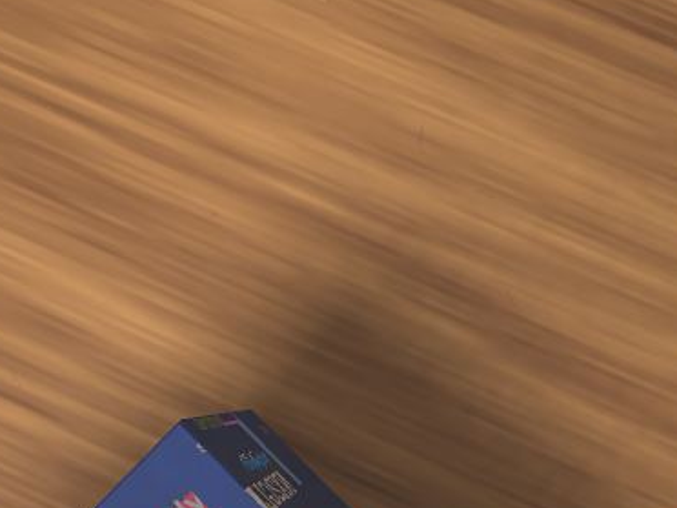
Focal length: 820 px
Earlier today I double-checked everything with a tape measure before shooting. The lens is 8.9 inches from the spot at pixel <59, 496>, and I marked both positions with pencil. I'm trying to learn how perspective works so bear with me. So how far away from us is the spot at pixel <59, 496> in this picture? 8.9 inches
